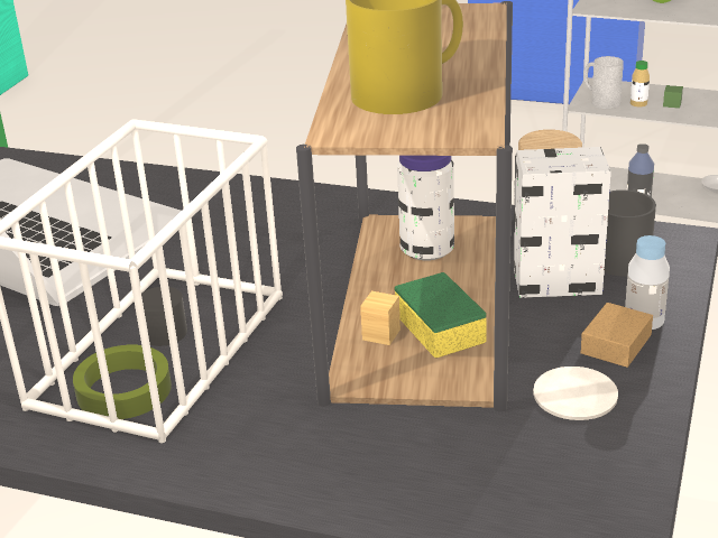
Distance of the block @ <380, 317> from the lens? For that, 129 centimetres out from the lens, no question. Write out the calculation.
Depth = 129.0 cm, as given
So the depth is 129.0 cm.
